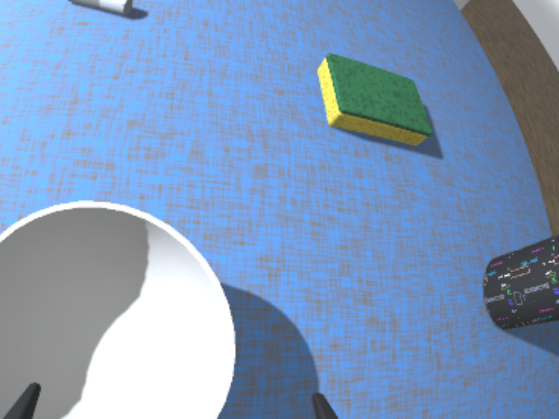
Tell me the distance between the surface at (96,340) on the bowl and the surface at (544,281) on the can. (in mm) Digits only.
339
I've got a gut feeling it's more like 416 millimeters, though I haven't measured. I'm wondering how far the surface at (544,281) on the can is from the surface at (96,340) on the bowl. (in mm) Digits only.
339
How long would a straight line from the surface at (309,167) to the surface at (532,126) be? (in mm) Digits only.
2684
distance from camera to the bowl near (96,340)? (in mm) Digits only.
170
